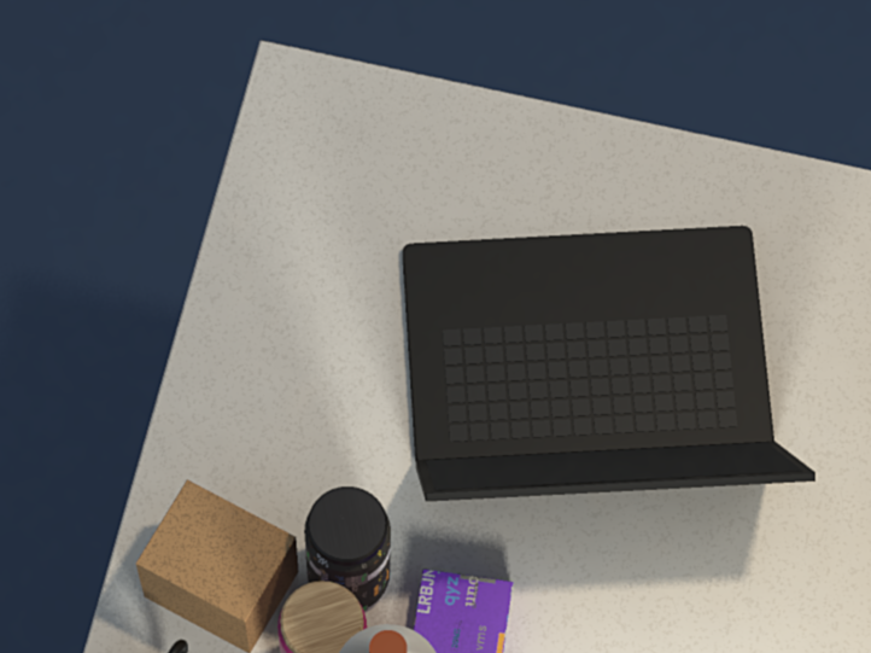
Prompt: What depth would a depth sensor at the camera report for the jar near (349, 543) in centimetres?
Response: 236 cm

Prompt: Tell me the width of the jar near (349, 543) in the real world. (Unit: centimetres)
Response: 7 cm

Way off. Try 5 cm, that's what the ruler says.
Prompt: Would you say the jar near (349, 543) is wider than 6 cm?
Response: no

